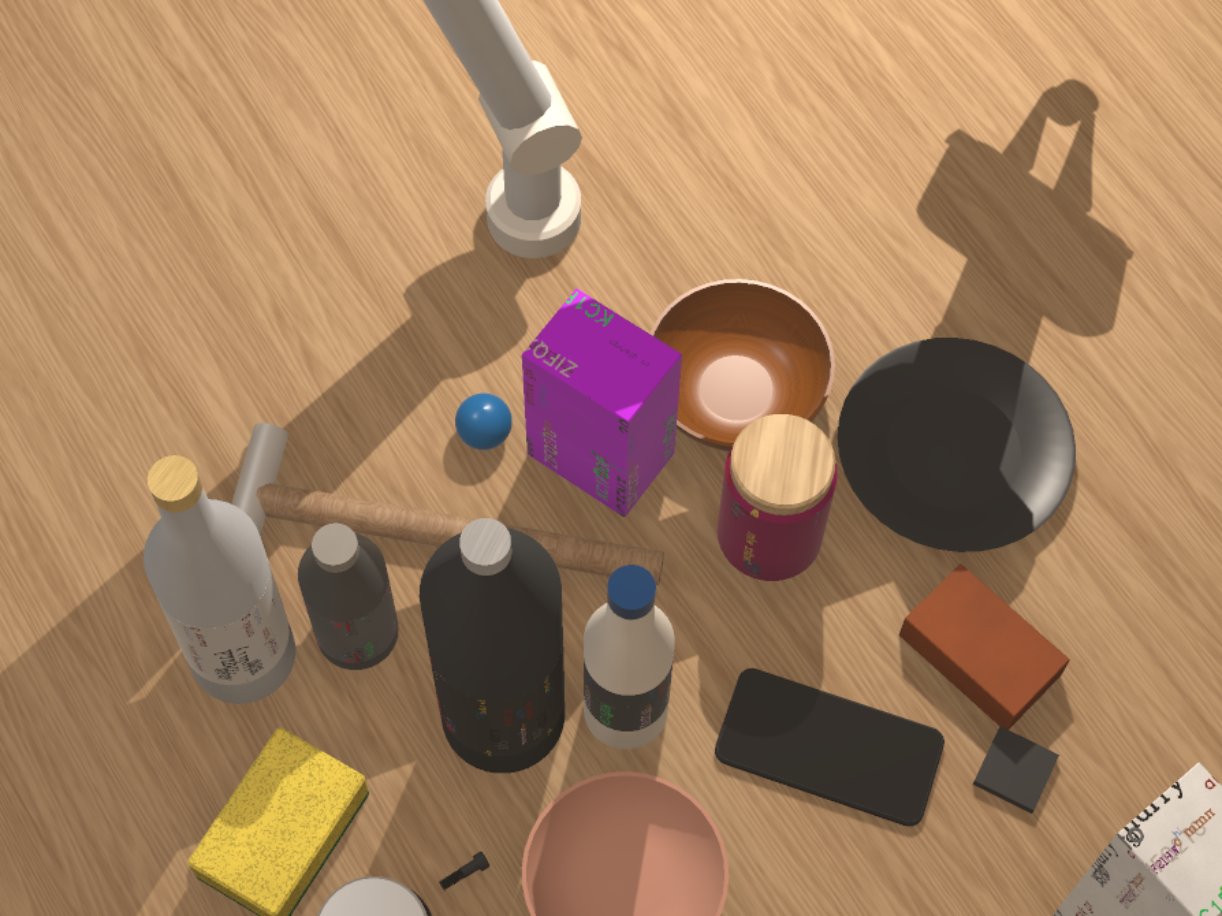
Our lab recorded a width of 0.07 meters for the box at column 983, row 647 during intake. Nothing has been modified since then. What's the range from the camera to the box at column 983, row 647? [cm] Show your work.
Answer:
True size = 7.0 cm (your figure)
Edge pixels: (951, 681), (1015, 611)
Apparent size = sqrt((1015 - 951)^2 + (681 - 611)^2) = 95 px
Focal length: about 2190 px
Depth = focal length * true size / apparent size = 2190 * 7.0 / 95 = 161.4 cm
